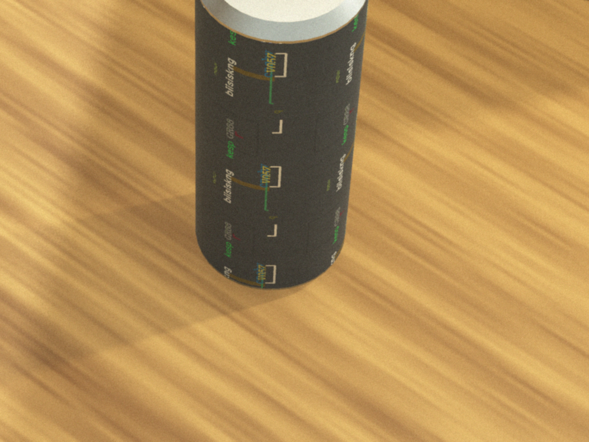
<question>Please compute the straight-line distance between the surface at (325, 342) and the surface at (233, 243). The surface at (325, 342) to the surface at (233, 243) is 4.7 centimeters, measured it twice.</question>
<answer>4.7 centimeters</answer>
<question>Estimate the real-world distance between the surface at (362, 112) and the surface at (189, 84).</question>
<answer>6.7 centimeters</answer>
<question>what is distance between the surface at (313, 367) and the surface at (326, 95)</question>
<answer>10.7 centimeters</answer>
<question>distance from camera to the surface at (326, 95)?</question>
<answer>59.5 centimeters</answer>
